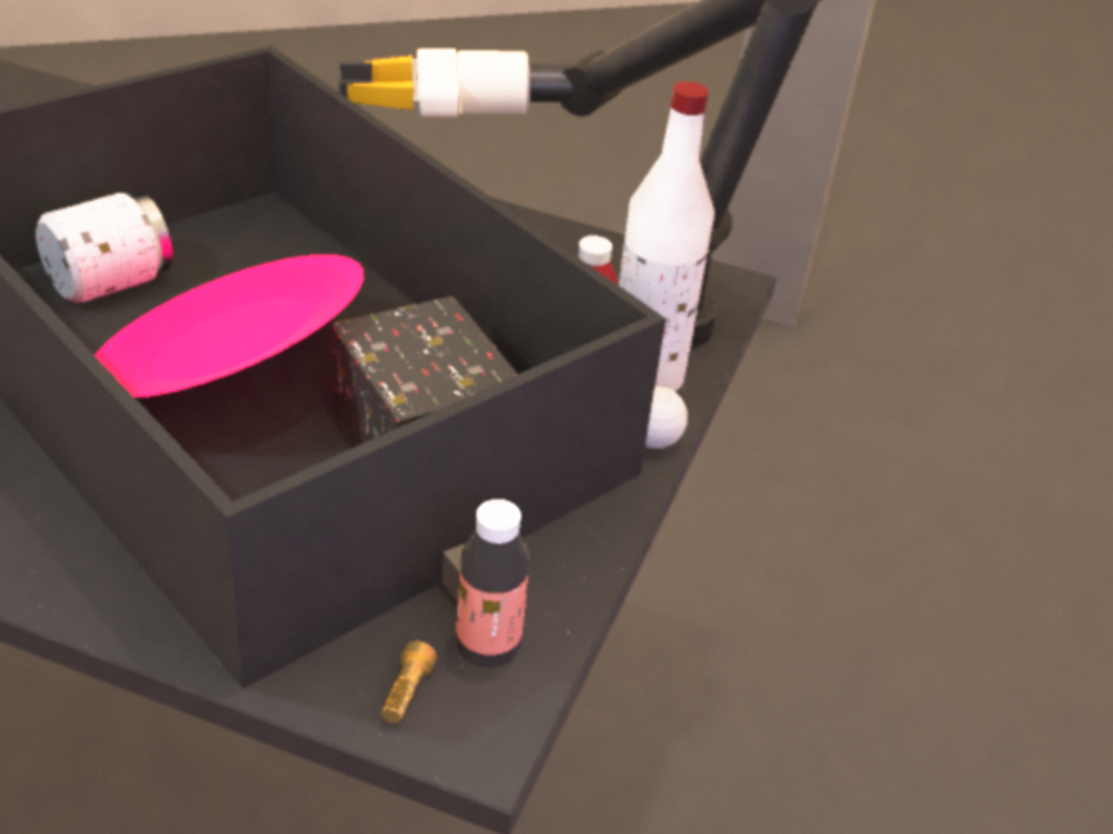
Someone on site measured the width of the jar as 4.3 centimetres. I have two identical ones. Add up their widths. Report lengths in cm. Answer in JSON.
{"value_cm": 8.6}
